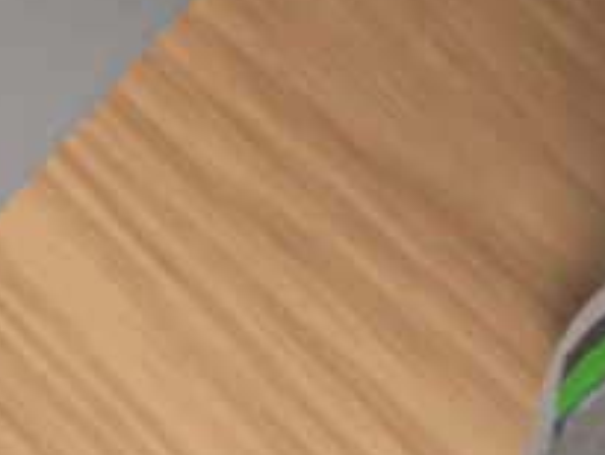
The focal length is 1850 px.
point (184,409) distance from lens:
281 mm.
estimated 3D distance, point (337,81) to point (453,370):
46 mm.
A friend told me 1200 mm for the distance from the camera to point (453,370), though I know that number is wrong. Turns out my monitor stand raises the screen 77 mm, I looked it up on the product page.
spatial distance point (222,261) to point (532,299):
47 mm.
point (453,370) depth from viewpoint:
274 mm.
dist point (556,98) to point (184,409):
73 mm.
